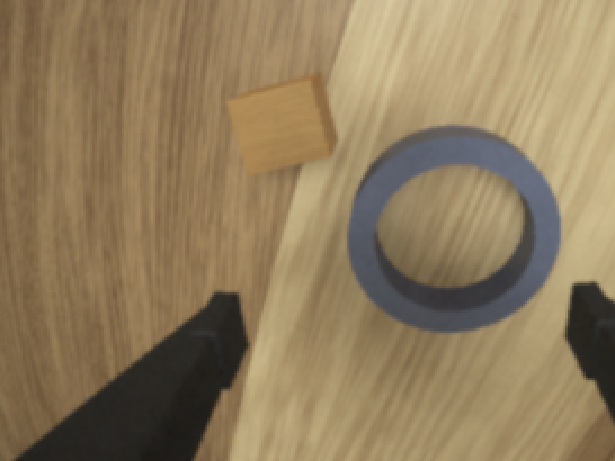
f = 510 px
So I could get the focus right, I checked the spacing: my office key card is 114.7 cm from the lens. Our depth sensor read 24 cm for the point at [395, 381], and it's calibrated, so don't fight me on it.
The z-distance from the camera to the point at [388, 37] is 17.7 cm.
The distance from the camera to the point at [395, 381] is 24 cm.
